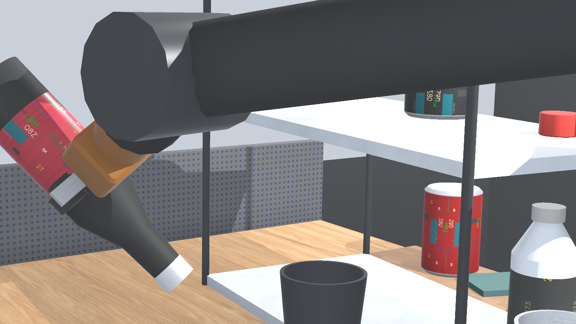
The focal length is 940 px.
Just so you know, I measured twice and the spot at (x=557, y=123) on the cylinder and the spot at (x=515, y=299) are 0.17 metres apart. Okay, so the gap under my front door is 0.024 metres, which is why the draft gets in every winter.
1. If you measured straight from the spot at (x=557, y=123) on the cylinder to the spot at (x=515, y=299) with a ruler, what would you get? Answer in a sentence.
The 3D distance between the spot at (x=557, y=123) on the cylinder and the spot at (x=515, y=299) comes to 0.17 metres.
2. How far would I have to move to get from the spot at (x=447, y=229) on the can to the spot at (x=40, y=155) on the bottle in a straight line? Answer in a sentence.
The Euclidean distance from the spot at (x=447, y=229) on the can to the spot at (x=40, y=155) on the bottle measures 0.603 metres.
